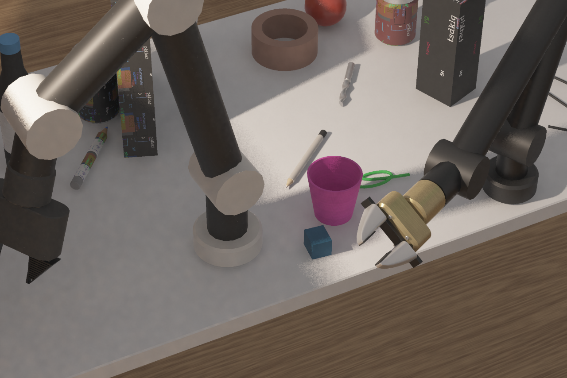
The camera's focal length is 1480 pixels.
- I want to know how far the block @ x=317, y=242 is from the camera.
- about 2.08 meters
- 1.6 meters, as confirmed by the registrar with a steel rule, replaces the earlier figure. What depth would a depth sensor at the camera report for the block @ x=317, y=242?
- 1.6 meters
